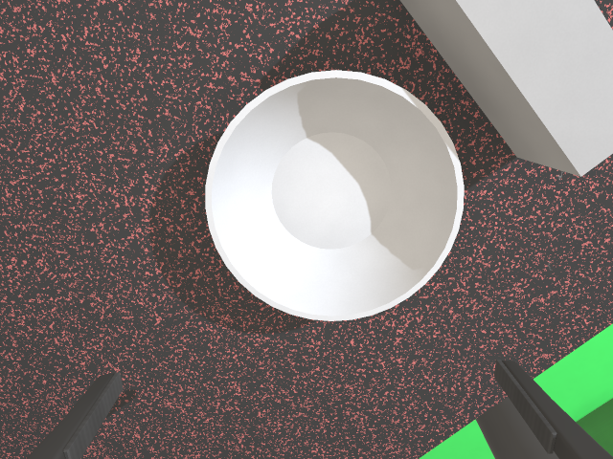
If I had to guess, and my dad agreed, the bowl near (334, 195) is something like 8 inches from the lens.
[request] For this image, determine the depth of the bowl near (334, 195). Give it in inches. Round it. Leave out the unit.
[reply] 9
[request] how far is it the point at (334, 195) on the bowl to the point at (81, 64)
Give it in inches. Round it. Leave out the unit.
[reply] 6
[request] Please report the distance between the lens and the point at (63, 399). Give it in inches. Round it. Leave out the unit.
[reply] 11
